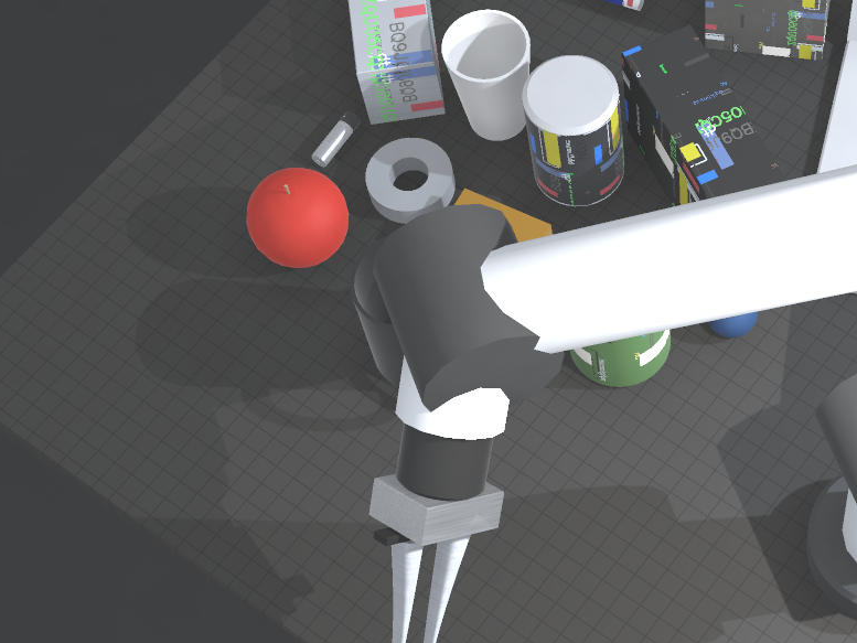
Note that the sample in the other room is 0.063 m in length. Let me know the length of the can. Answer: 0.12 m
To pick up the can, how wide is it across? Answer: 0.07 m
